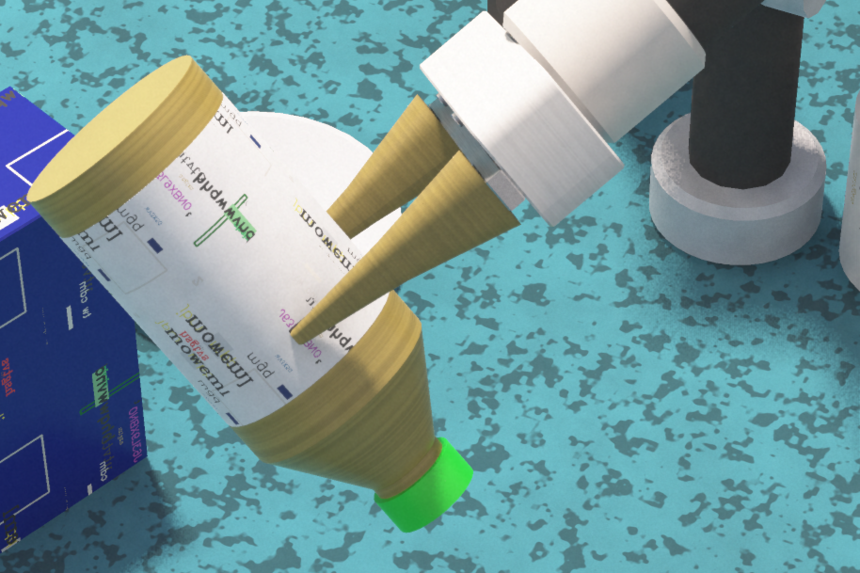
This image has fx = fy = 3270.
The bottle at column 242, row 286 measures 6.6 cm across.
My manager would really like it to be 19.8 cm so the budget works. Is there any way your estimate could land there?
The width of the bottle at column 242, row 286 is 6.6 cm.
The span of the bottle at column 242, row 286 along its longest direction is 16.4 cm.
